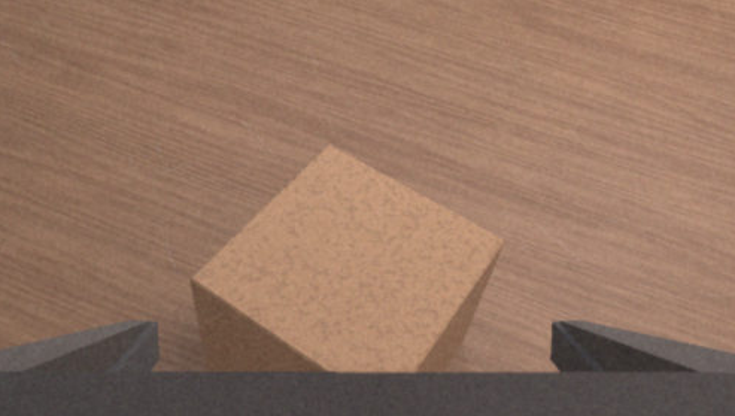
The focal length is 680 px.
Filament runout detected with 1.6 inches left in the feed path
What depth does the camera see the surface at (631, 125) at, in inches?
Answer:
17.2 inches.
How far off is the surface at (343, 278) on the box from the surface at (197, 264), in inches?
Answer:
4.9 inches.
